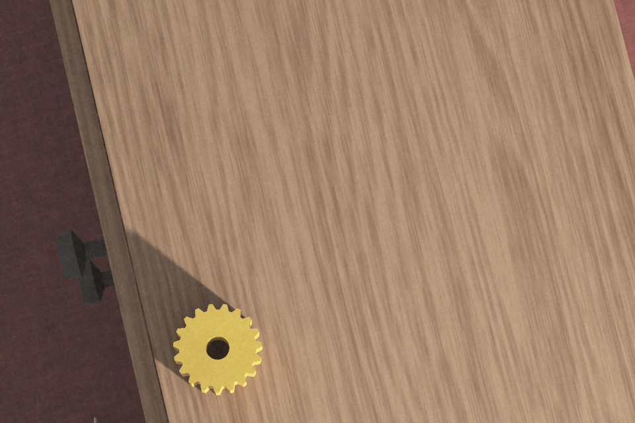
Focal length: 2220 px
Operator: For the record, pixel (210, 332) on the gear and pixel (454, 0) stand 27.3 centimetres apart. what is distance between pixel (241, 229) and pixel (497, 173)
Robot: 17 centimetres
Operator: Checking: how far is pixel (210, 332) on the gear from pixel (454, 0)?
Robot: Straight line: 27.3 centimetres.
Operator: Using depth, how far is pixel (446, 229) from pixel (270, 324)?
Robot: 12.9 centimetres
